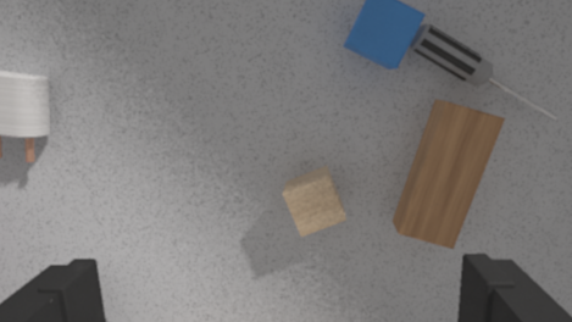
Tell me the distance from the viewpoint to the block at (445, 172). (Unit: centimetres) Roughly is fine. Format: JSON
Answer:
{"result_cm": 21}
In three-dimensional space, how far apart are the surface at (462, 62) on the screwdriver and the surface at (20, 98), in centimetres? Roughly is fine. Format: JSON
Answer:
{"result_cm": 23}
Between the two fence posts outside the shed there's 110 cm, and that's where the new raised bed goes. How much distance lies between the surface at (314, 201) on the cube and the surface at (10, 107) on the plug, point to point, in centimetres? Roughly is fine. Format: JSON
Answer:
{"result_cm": 17}
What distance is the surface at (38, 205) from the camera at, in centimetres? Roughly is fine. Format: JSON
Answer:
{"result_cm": 26}
